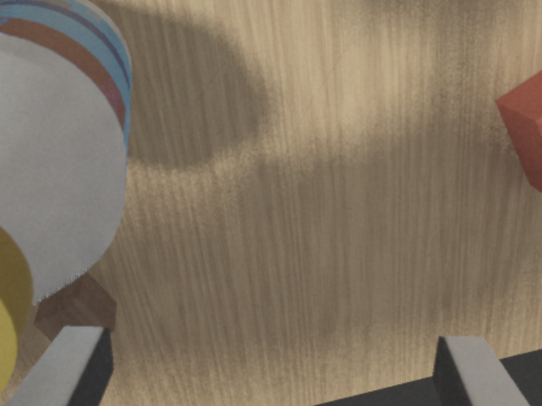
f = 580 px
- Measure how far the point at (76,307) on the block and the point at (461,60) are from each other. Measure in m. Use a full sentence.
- The Euclidean distance from the point at (76,307) on the block to the point at (461,60) measures 0.188 m.
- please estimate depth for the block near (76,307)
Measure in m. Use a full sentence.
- The block near (76,307) has a depth from the camera of 0.23 m.
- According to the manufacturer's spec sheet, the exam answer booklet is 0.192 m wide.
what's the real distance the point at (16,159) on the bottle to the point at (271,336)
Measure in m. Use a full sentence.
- The vector from the point at (16,159) on the bottle to the point at (271,336) has a length of 0.209 m.
